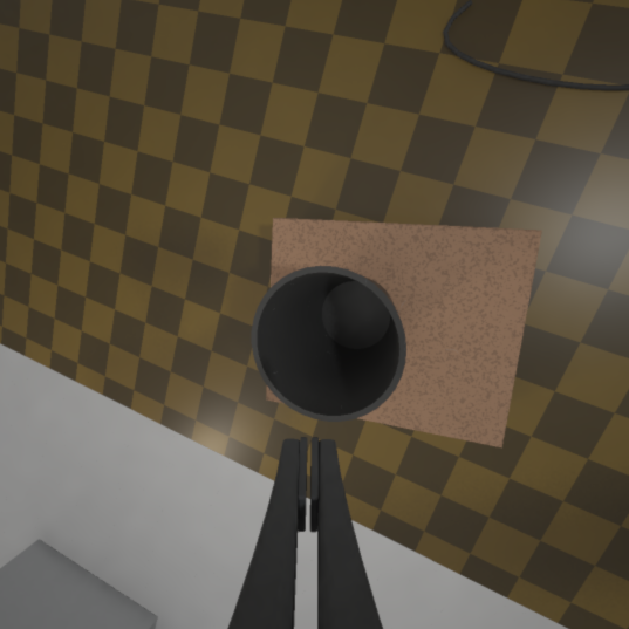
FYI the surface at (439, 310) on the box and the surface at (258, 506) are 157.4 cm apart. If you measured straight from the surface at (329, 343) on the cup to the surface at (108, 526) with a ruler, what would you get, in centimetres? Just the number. 221.5
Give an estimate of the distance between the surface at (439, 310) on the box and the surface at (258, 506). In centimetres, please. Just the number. 157.4
